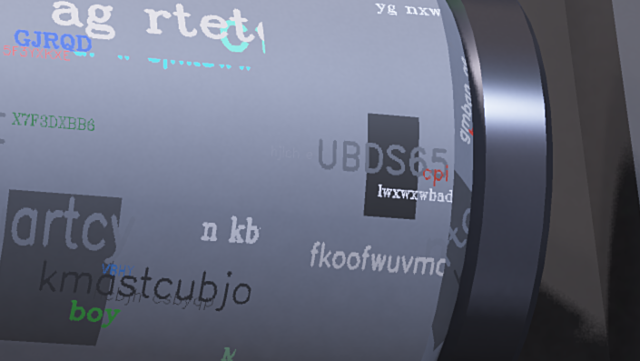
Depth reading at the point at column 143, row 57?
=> 560 millimeters.
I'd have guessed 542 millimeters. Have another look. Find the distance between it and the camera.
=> 560 millimeters.
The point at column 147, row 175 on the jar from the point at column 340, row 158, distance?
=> 33 millimeters.
